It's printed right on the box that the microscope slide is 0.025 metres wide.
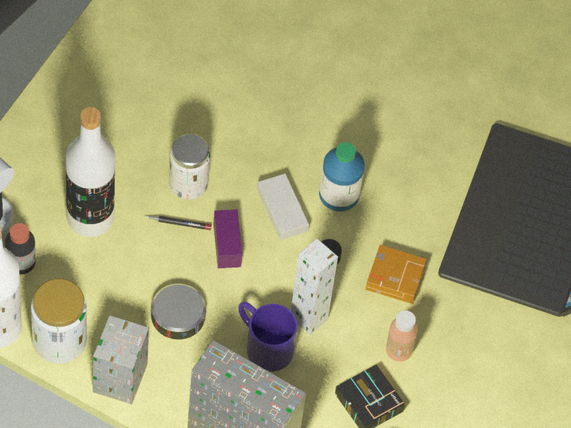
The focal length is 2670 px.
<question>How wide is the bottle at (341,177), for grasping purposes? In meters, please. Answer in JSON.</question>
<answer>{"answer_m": 0.06}</answer>
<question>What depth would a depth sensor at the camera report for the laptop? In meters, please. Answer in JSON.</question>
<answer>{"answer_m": 4.27}</answer>
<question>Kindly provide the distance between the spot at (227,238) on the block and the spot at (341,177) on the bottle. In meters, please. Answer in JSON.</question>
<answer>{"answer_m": 0.2}</answer>
